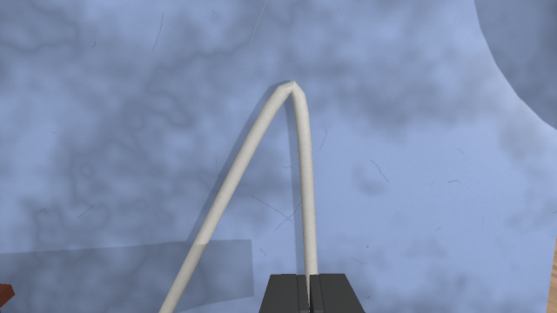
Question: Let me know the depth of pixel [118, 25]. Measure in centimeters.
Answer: 12 centimetres

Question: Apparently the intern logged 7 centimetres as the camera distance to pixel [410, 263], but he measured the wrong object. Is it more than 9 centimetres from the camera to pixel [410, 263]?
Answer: Yes

